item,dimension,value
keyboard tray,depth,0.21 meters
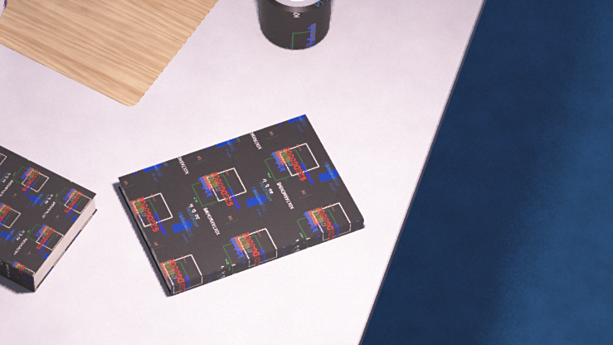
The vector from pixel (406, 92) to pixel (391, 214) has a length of 0.19 meters.
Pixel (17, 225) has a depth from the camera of 2.65 meters.
